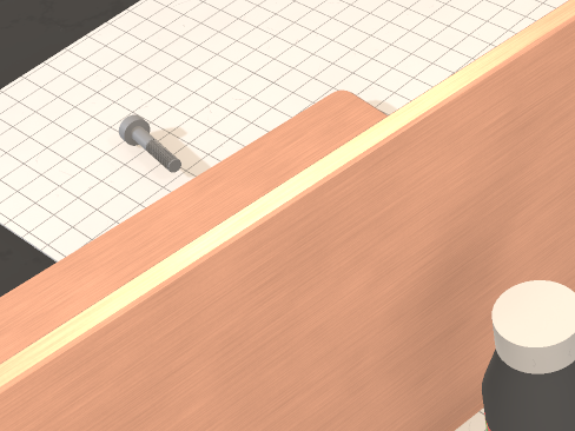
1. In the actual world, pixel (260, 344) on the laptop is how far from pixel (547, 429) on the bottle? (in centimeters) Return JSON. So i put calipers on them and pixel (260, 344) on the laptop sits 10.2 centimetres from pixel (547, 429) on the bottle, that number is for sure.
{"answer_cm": 10.2}
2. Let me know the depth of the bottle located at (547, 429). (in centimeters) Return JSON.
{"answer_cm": 44.8}
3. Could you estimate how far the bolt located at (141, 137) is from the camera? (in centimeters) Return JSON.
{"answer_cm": 72.6}
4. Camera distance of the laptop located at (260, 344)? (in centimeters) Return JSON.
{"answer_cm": 42.3}
